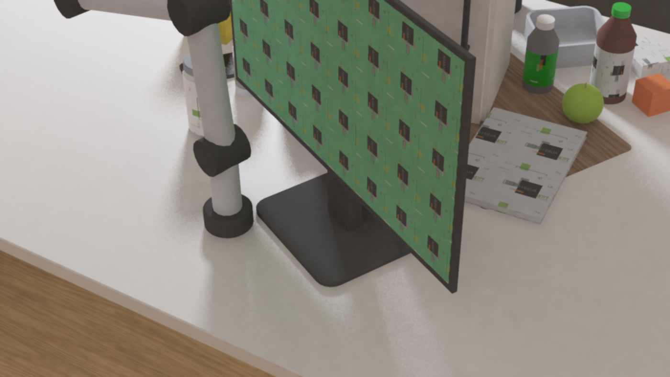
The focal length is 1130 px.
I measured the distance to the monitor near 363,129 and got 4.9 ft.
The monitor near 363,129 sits 4.9 ft from the camera.
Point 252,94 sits 5.8 ft from the camera.
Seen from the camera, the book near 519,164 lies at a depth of 5.9 ft.
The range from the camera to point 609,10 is 7.7 ft.
